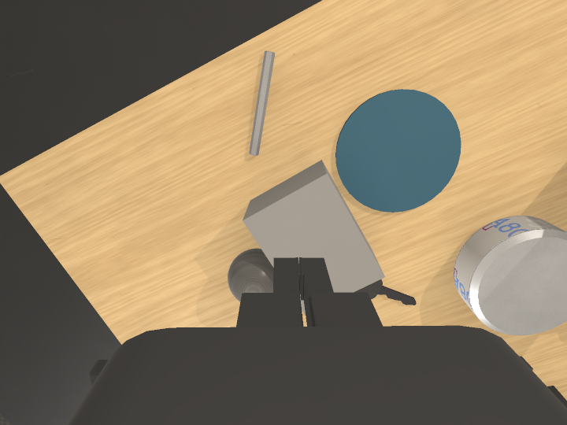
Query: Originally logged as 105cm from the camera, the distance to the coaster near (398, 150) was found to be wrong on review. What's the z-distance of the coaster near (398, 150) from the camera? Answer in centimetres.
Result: 25.1cm.
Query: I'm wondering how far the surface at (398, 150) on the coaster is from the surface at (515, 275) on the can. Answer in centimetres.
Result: 11.7cm.
